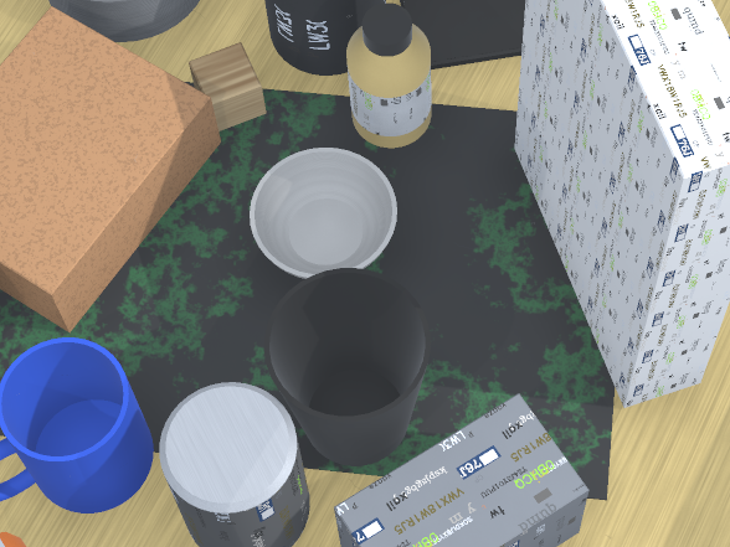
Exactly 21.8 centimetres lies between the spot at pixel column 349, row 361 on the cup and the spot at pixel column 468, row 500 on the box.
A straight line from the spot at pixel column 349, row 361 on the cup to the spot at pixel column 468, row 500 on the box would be 21.8 centimetres long.
